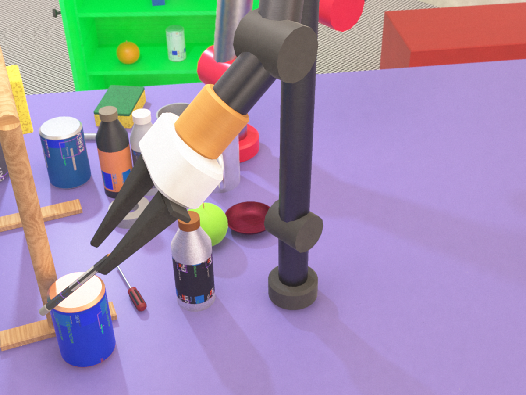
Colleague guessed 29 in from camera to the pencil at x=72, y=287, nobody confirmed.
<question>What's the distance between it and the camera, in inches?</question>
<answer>Roughly 31.4 in</answer>
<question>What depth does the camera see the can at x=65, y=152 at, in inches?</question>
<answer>Roughly 50.3 in</answer>
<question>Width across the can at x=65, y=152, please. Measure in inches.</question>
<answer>Roughly 2.8 in</answer>
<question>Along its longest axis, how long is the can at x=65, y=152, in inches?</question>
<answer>Roughly 5 in</answer>
